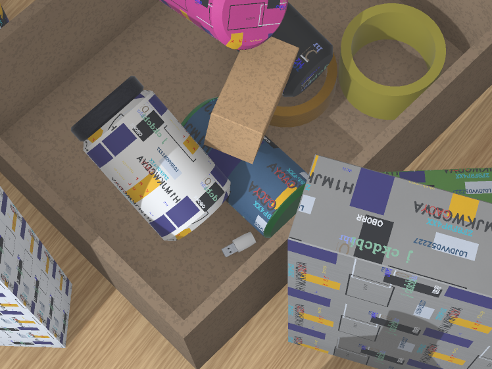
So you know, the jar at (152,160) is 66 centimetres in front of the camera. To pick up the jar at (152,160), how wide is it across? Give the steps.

Depth ≈ 66.0 cm (from the question)
Opposite edges: (119, 190), (187, 131)
Apparent size = √((187 − 119)² + (190 − 131)²) = 90 px
Focal length ≈ 990 px
True size = depth × apparent size / focal length = 66.0 × 90 / 990 = 6.0 cm
